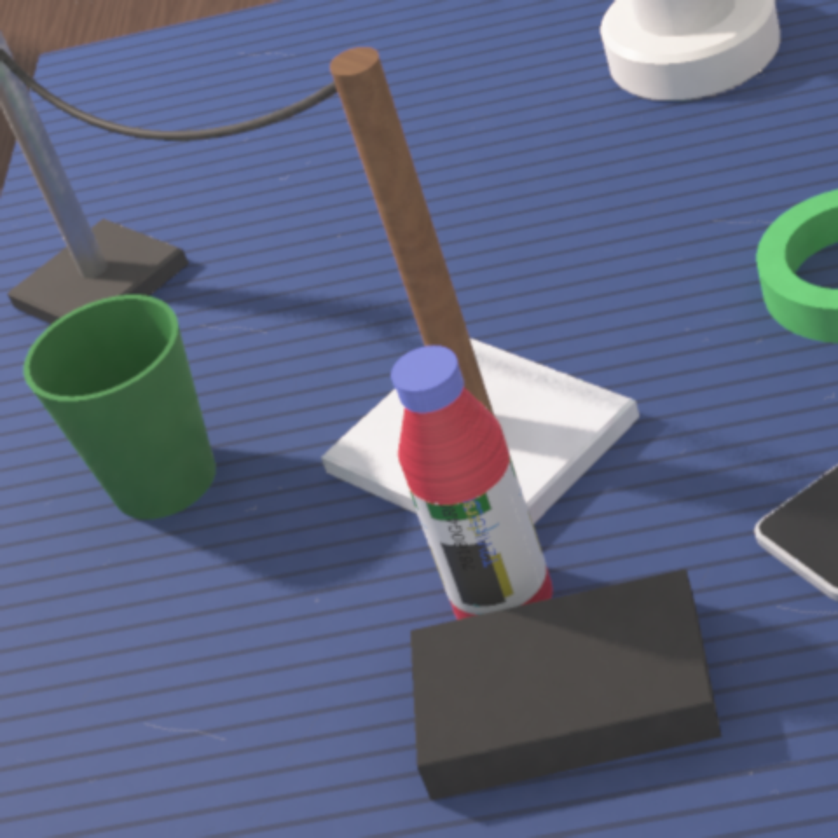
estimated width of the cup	0.072 m
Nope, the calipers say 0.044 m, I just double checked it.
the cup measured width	0.044 m
